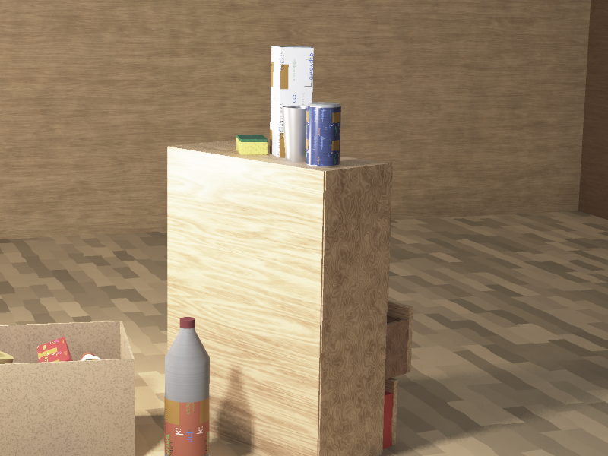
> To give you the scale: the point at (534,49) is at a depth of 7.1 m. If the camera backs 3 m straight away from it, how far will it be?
10.1 m
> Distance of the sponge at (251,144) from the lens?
3.44 m
